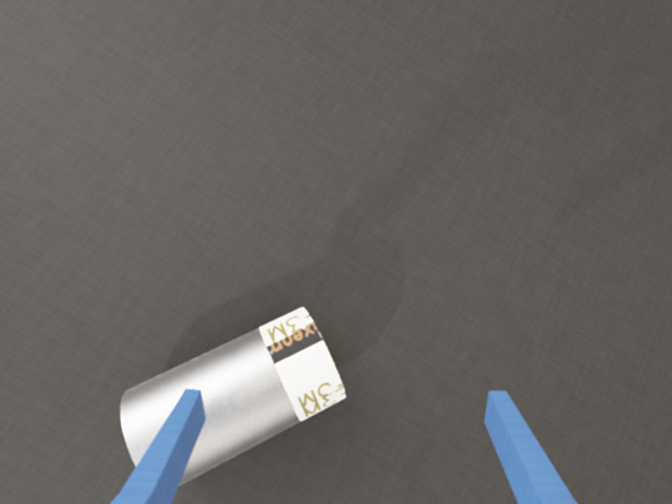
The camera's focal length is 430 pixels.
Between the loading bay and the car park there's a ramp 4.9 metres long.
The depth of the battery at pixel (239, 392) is 0.12 metres.
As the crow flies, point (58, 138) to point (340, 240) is 0.11 metres.
